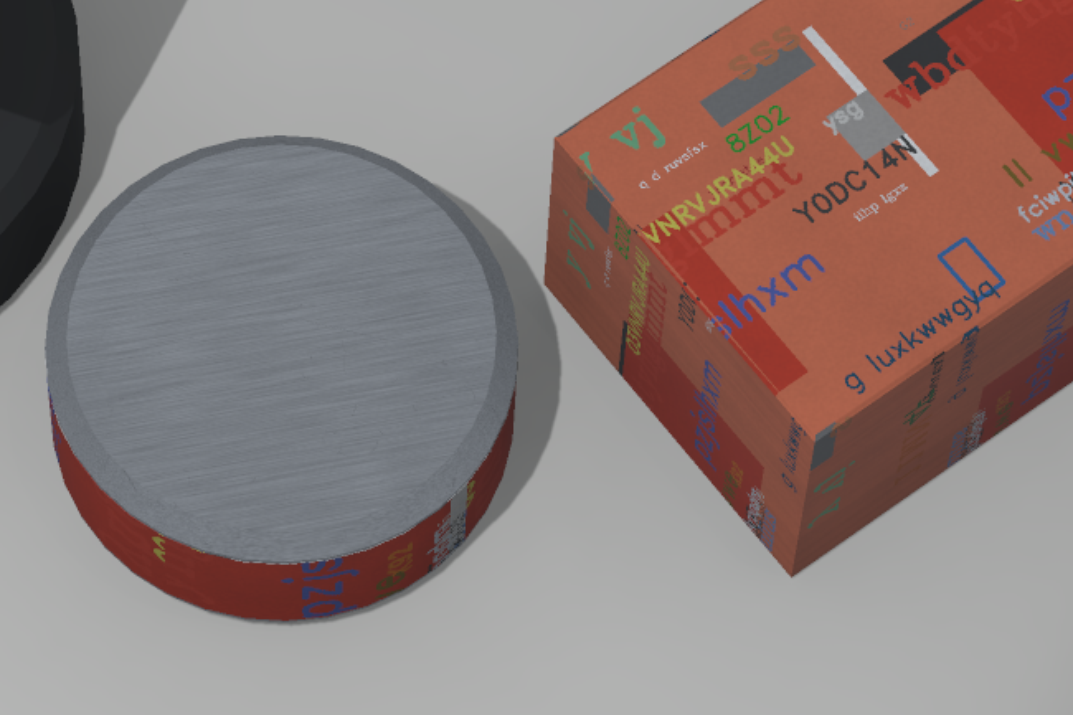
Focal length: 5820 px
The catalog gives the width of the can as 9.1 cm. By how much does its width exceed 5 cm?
That would be 4.1 cm.

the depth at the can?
The depth is 113.1 cm.

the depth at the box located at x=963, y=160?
112.4 cm.

